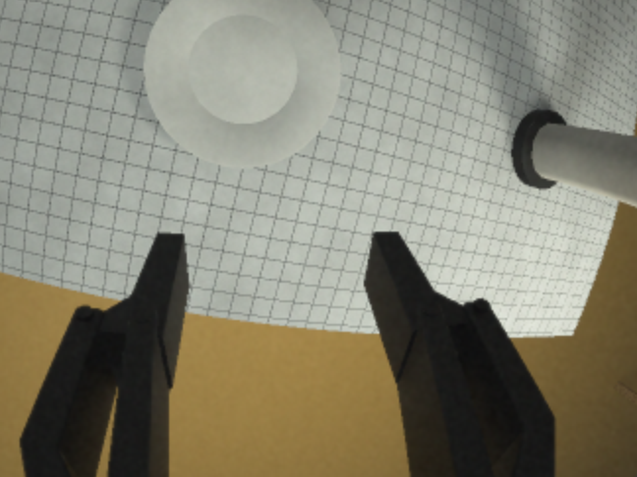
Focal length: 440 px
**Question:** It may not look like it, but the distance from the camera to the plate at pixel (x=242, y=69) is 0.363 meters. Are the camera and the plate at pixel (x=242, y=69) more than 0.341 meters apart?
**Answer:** yes

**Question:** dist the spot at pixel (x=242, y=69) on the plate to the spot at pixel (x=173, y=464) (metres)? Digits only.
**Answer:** 1.494

